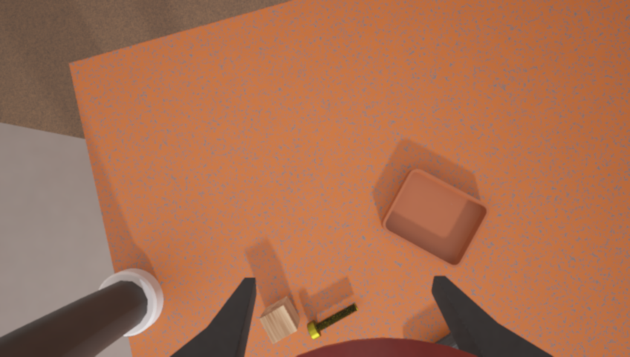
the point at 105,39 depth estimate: 1.24 metres
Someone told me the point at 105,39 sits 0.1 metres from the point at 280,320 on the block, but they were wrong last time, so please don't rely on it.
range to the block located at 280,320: 0.41 metres
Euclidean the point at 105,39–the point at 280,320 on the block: 1.34 metres
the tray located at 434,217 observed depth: 0.44 metres
